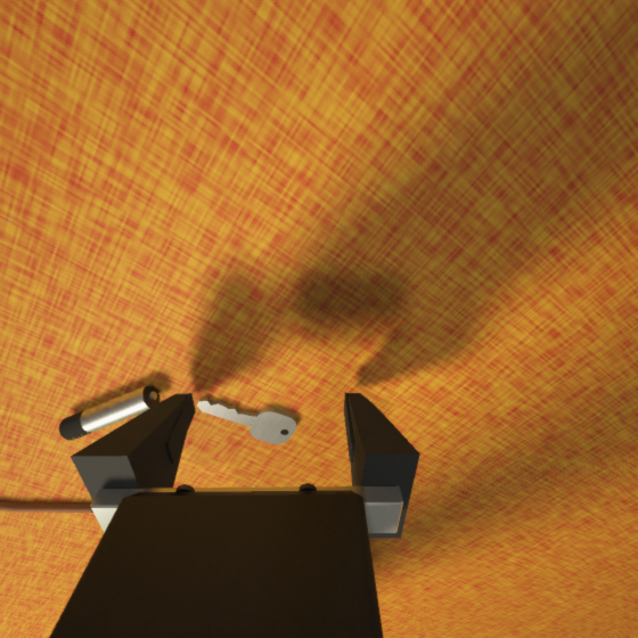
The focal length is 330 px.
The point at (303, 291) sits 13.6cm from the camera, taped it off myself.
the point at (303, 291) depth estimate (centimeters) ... 13.6
